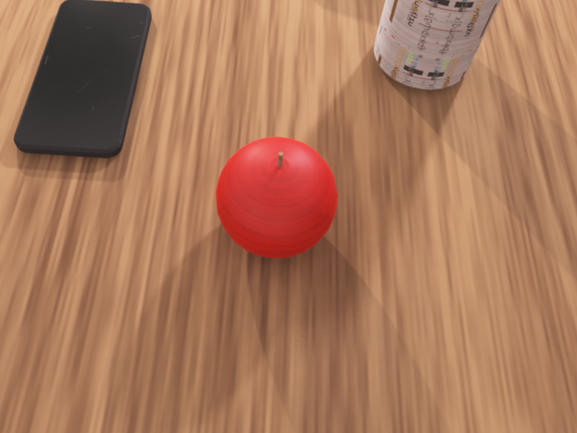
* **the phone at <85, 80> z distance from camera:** 0.4 metres
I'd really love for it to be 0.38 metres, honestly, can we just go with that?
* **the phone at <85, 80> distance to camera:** 0.4 metres
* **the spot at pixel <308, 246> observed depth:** 0.32 metres
